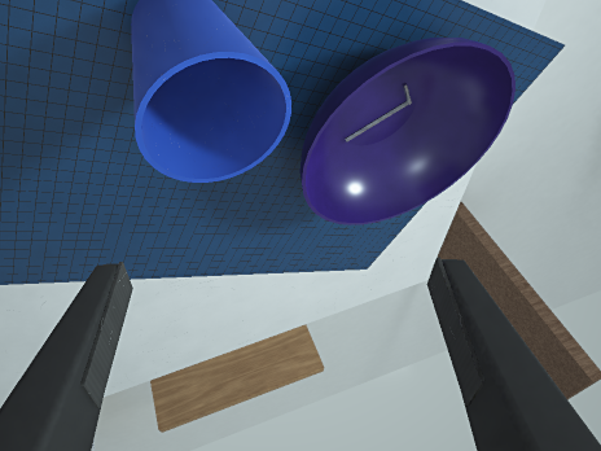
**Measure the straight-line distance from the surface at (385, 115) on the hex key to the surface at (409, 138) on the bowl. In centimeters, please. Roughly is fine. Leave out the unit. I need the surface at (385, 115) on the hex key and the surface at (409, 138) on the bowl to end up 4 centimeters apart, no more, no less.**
5

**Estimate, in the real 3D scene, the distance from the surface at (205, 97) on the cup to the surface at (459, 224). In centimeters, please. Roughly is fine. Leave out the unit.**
227

